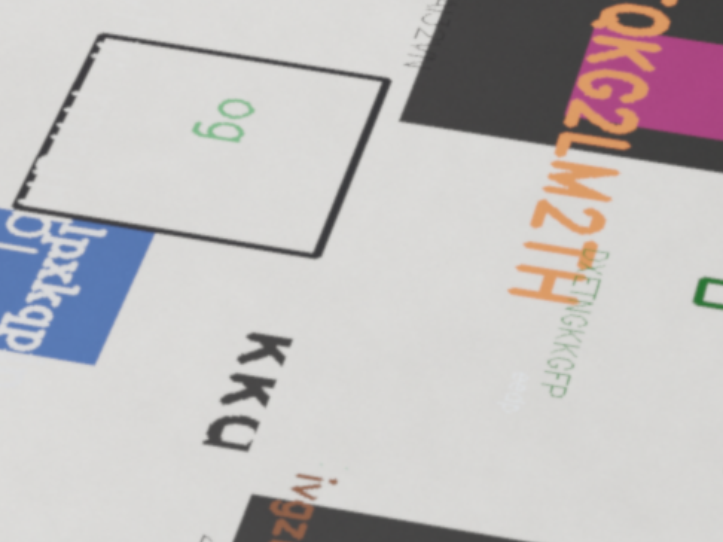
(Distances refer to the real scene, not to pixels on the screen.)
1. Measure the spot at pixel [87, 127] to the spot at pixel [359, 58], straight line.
2.9cm
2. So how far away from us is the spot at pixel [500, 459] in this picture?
38.8cm
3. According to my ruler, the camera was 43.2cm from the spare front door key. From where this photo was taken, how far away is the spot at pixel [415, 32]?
44.1cm
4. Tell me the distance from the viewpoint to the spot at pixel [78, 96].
43cm
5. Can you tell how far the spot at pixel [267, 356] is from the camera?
39.8cm
